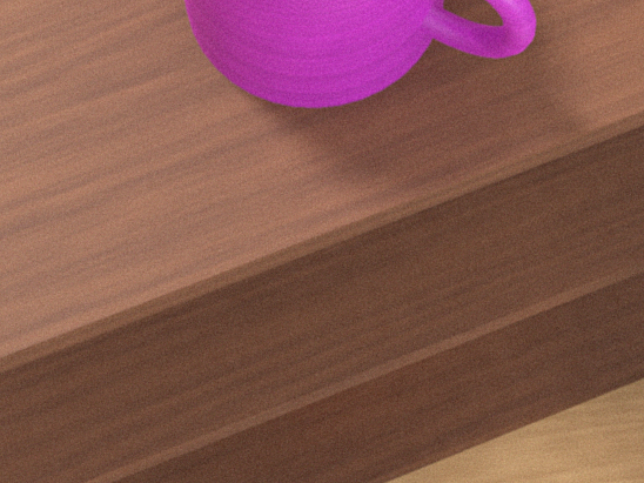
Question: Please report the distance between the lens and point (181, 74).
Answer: Approx. 768mm.

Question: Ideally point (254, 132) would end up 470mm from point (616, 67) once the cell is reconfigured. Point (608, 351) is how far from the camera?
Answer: Approx. 1051mm.

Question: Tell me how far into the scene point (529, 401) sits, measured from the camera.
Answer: Approx. 1044mm.

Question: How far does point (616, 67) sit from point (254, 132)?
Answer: Approx. 120mm.

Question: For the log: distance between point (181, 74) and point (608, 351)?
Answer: Approx. 348mm.

